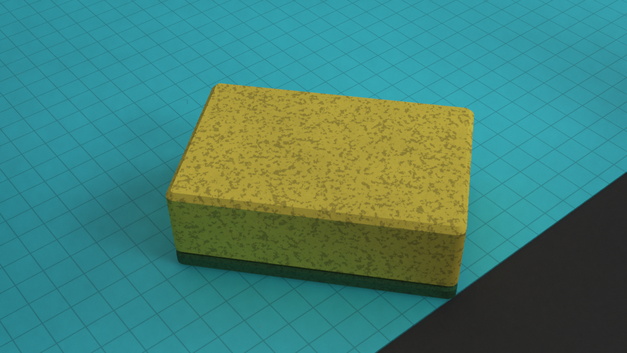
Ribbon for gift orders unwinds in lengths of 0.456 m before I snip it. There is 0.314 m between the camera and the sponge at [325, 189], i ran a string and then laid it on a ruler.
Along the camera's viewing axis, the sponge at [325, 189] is 0.314 m out.
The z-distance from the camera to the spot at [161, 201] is 0.367 m.
